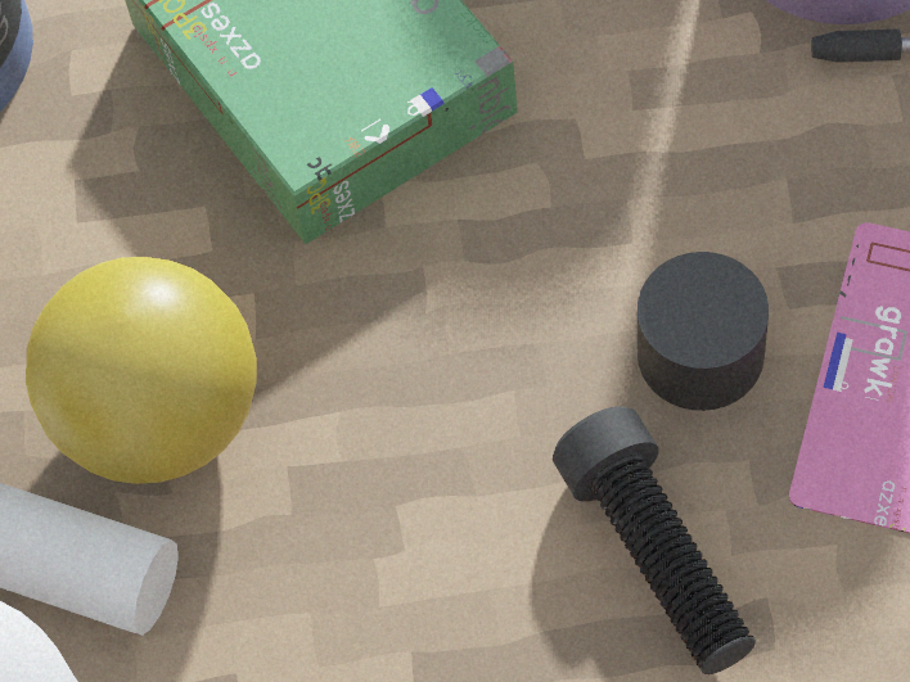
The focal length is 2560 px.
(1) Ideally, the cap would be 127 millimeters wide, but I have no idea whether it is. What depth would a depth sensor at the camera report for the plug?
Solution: Maybe 704 millimeters.
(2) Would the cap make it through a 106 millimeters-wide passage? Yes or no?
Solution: Yes
